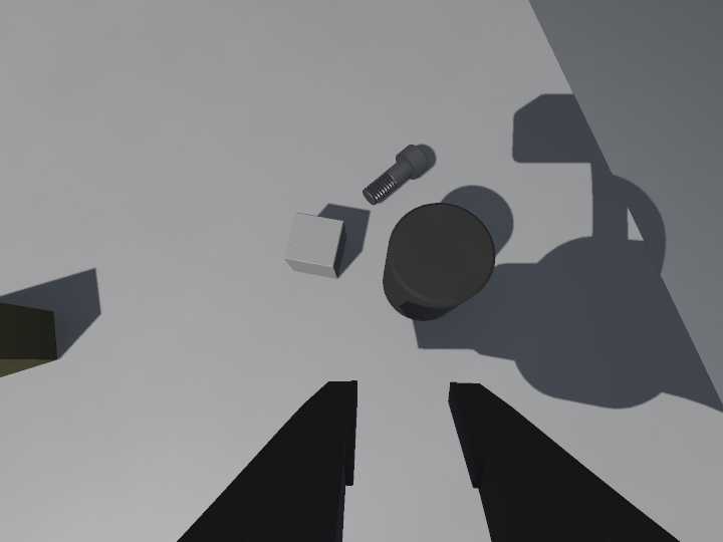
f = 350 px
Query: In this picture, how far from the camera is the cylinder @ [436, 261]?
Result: Depth: 12.2 cm.
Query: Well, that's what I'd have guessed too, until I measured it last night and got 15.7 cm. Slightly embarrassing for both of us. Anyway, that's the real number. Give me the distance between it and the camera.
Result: 15.7 cm from the camera.
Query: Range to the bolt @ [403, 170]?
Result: 22.3 cm.
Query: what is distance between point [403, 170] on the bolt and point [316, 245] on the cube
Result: 7.7 cm
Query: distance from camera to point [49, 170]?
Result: That's 24.6 cm.
